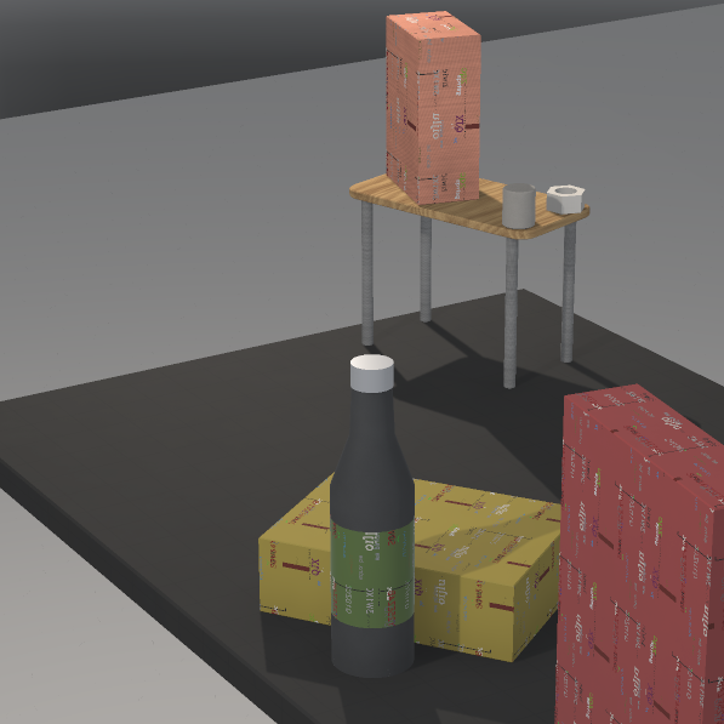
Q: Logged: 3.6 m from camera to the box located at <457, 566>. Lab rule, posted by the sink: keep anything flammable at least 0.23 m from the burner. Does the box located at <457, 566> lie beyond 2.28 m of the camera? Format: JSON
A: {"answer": true}
